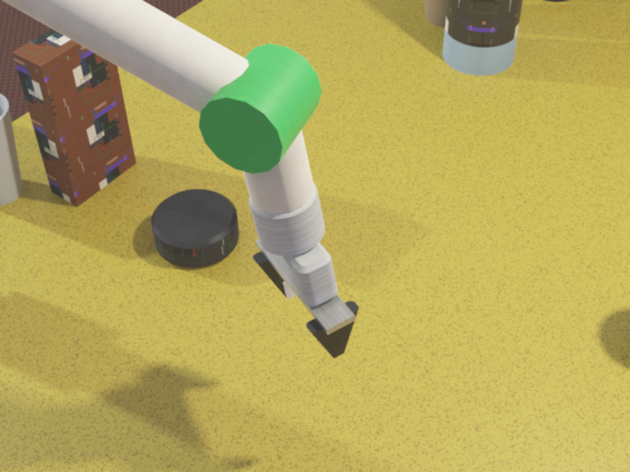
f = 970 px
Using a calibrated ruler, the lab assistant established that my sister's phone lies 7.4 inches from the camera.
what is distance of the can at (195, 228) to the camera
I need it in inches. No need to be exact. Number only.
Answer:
37
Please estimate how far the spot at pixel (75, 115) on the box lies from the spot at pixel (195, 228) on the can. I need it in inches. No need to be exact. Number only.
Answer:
6
